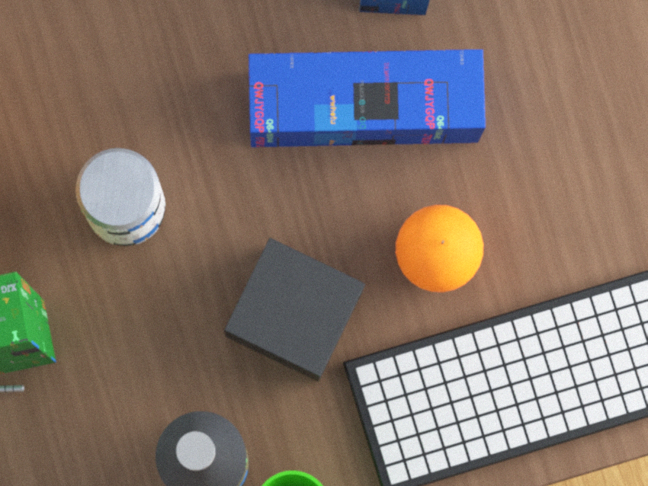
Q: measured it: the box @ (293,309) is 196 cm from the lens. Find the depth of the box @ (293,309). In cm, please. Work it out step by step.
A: Distance from the camera ≈ 196.0 cm (from the question)
Answer: 196.0 cm
